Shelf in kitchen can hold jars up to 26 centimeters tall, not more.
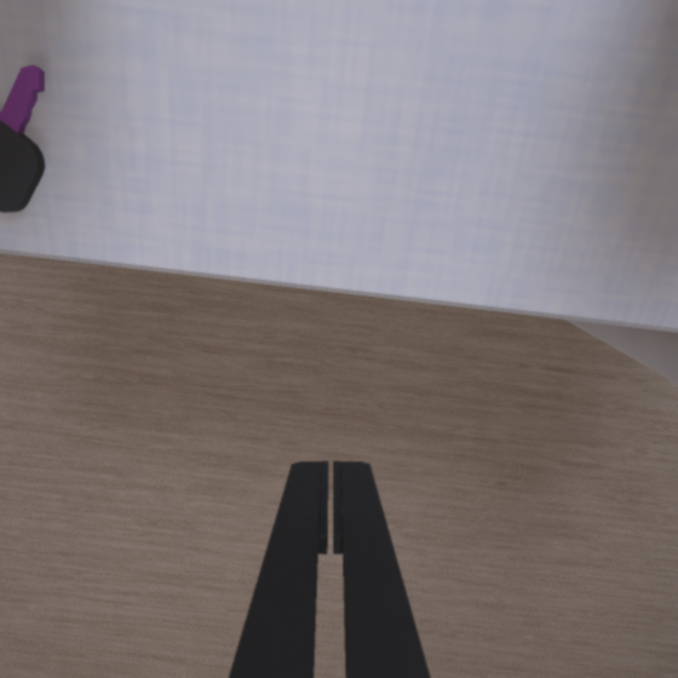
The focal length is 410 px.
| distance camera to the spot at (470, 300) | 14 centimeters |
